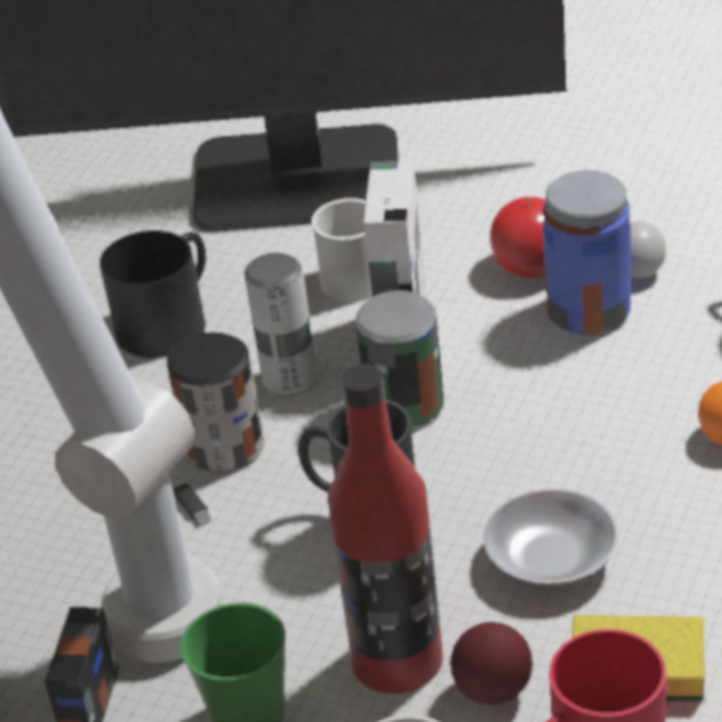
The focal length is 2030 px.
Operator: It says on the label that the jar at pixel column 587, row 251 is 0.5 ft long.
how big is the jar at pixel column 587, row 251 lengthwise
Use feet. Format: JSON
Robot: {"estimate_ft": 0.5}
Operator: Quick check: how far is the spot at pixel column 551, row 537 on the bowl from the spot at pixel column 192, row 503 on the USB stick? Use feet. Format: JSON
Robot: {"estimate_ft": 1}
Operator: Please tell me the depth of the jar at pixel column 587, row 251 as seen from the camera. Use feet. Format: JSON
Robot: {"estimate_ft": 6.1}
